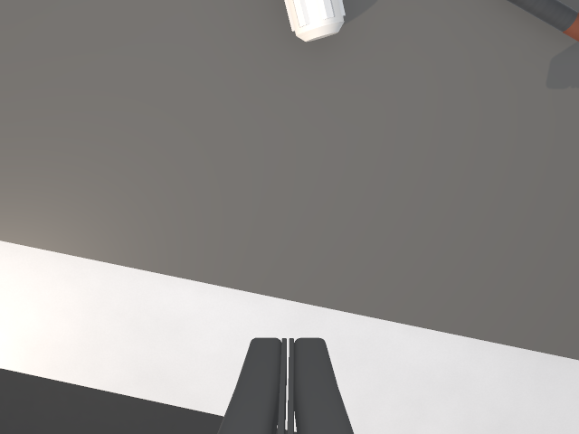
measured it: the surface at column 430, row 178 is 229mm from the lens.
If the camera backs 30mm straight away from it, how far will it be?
That comes to 259mm.
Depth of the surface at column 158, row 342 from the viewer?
264mm.
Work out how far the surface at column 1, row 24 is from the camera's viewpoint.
That's 211mm.
